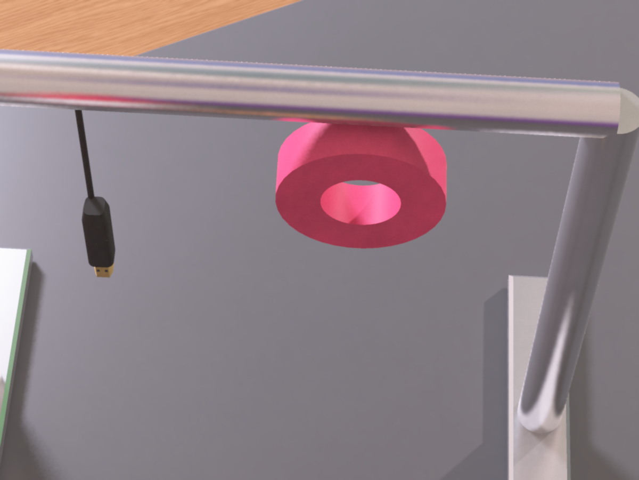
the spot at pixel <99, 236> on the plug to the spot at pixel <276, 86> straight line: 13 centimeters.
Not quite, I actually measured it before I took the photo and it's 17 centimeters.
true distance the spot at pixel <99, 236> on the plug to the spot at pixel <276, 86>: 17 centimeters.
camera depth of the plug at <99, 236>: 107 centimeters.
